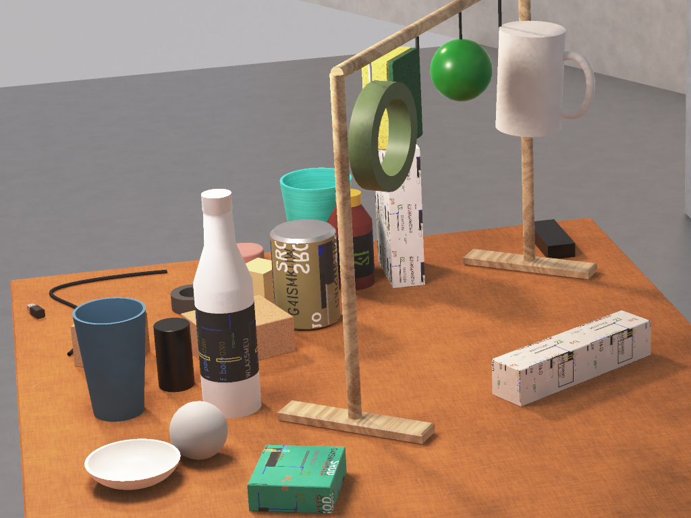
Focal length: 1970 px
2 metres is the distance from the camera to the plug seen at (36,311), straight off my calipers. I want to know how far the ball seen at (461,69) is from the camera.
1.82 metres
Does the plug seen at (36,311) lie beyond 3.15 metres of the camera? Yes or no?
no
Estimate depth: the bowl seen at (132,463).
1.67 metres
